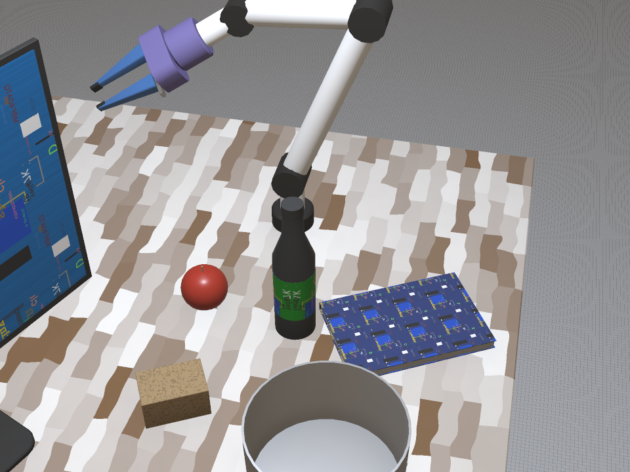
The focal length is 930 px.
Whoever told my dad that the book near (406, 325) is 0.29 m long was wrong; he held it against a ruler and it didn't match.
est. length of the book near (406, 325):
0.22 m
